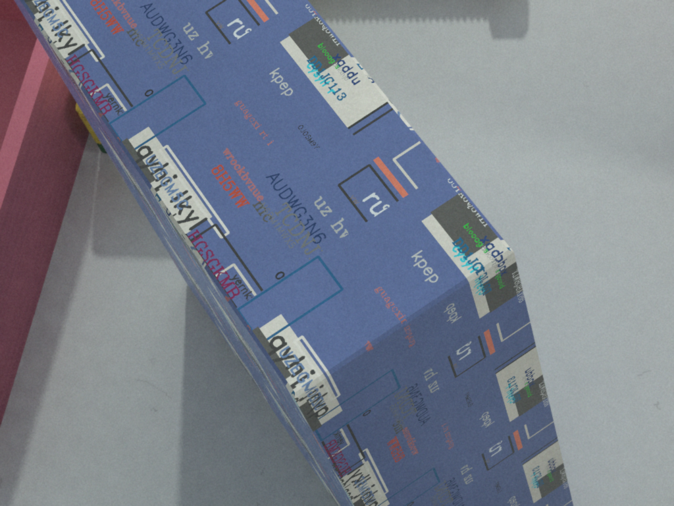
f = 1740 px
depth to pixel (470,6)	65.9 centimetres
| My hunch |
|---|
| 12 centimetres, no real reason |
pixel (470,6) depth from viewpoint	65.9 centimetres
